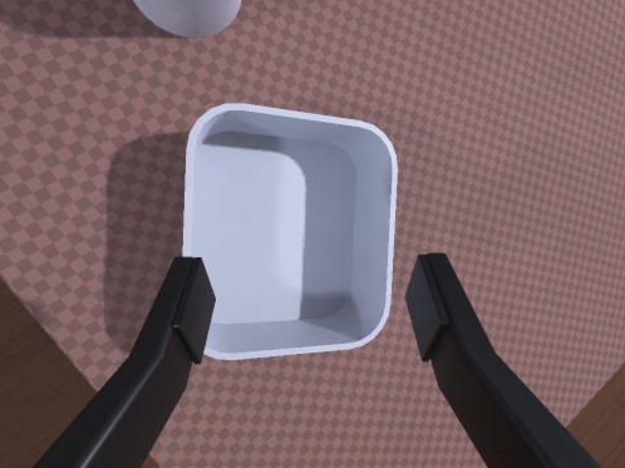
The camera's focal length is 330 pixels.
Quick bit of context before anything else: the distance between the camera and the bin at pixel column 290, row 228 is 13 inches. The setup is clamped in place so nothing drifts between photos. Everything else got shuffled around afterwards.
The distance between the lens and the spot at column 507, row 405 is 3.2 inches.
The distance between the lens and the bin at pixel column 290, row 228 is 13 inches.
